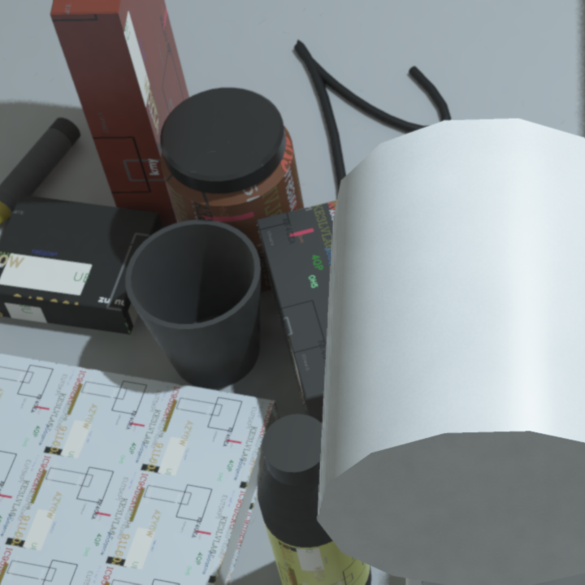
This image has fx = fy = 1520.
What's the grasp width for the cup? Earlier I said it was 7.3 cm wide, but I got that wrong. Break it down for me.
Depth ≈ 82.5 cm
Edges: (132, 304), (259, 304)
Span in pixels = 259 − 132 = 127 px
True span = depth × span in pixels ÷ focal length = 82.5 × 127 ÷ 1520 = 6.9 cm
